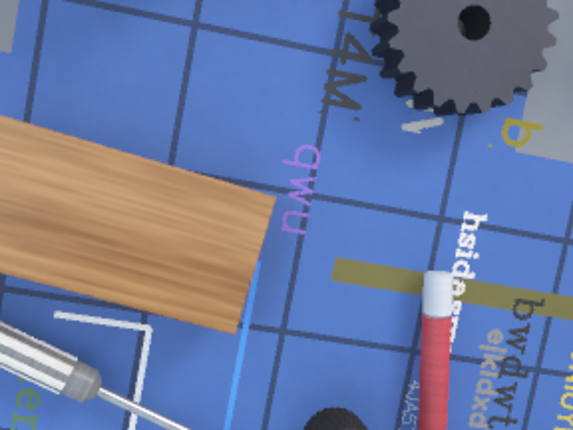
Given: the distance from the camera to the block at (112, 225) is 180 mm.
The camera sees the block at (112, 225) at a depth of 180 mm.
